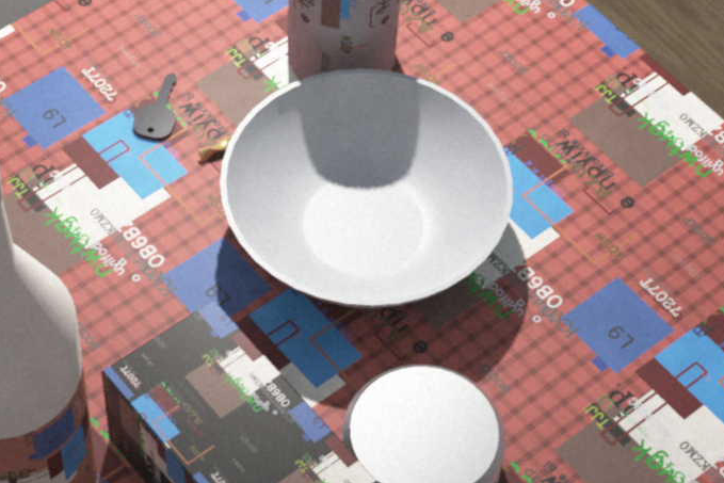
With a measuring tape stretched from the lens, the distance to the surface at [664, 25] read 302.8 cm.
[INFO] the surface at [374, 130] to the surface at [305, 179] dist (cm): 6.6
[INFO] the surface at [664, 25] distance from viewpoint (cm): 302.8
